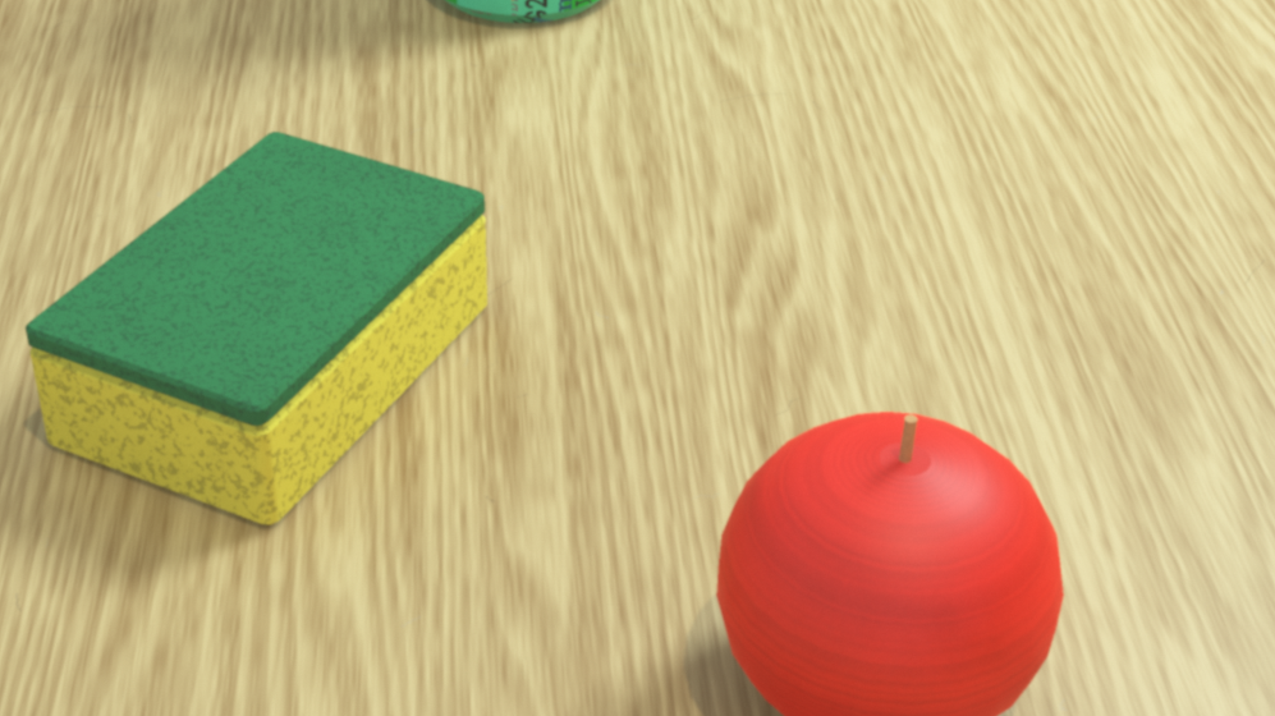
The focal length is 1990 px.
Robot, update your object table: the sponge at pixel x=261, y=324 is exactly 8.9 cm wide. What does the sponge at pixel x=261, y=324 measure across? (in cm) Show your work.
Physical size ≈ 8.9 cm, as given
There's nothing to calculate: the width is 8.9 cm.
